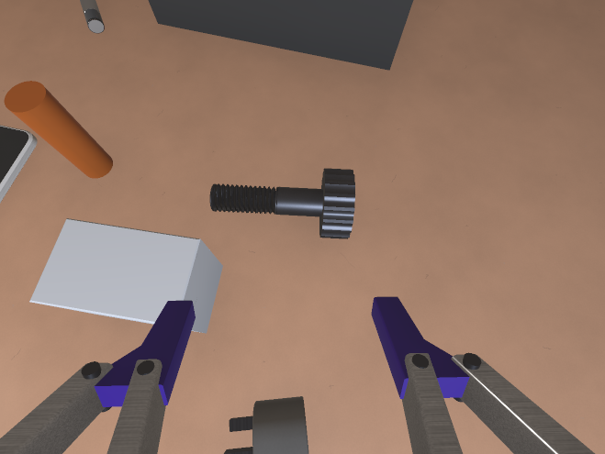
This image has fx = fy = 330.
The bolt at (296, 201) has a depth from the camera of 0.217 m.
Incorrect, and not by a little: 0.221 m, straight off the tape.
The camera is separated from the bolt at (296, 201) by 0.221 m.
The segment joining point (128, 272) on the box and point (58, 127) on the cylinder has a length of 0.117 m.
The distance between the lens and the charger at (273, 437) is 0.169 m.
